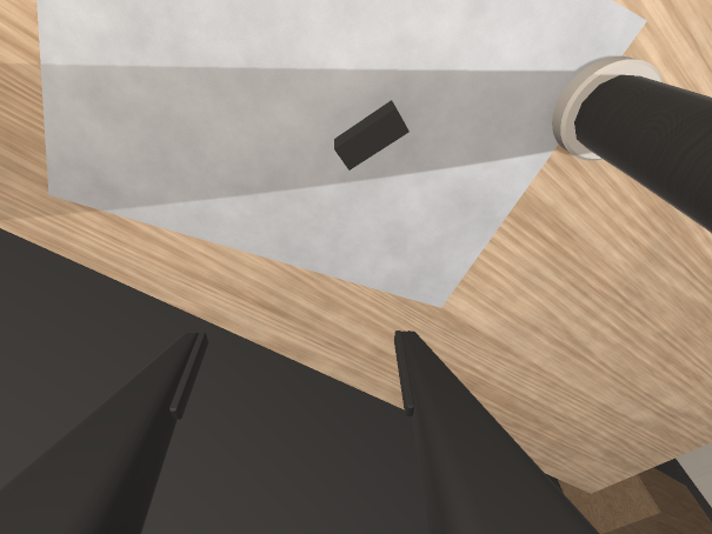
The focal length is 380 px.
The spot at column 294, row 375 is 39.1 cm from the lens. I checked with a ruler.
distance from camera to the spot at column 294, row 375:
39.1 cm
